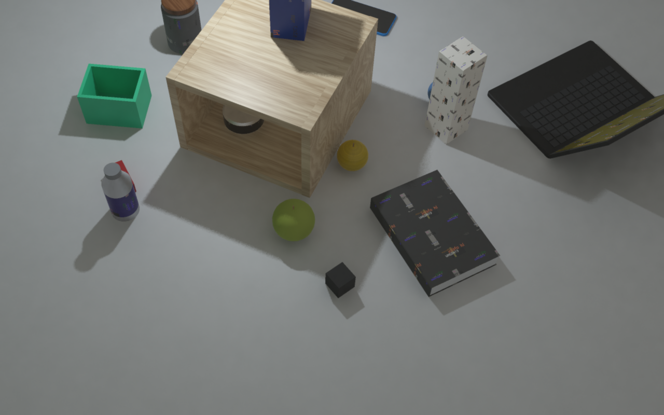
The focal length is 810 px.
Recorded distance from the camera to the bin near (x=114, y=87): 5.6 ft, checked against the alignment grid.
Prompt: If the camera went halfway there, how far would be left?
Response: 2.8 ft

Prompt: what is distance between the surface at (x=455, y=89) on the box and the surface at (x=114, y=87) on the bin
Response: 2.3 ft

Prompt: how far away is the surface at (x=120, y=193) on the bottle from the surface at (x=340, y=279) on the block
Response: 1.4 ft

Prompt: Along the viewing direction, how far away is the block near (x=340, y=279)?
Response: 4.8 ft

